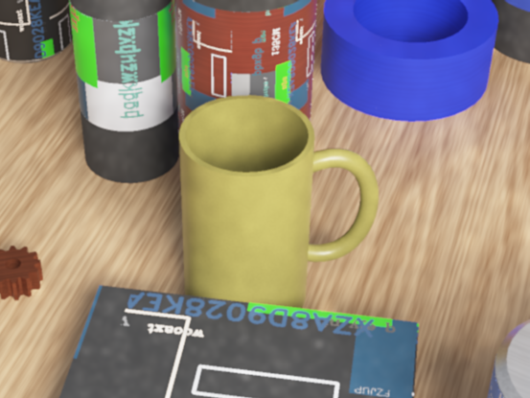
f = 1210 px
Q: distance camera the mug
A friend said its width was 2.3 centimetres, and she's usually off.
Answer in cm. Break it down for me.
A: Real size ~ 10.4 cm
Edge pixels: (181, 201), (378, 201)
Size in pixels = 378 - 181 = 197 px
Distance from the camera = focal length * real size / size in pixels = 1210 * 10.4 / 197 = 63.9 cm
